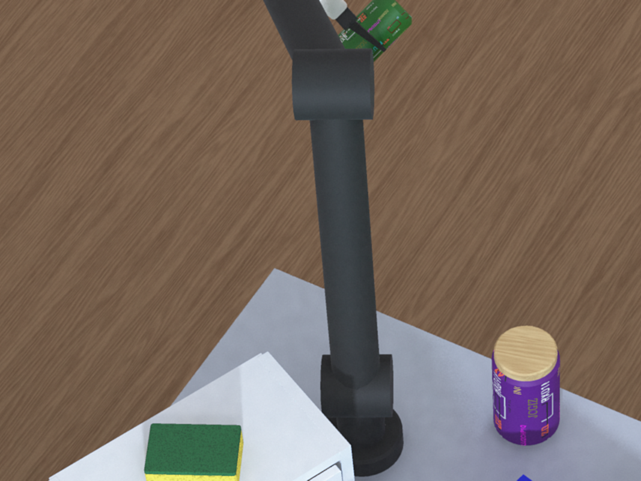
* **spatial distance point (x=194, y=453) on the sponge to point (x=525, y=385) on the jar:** 0.45 metres
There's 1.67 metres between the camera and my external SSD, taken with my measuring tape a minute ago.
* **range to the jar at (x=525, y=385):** 3.08 metres
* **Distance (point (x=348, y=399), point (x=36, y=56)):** 1.98 metres
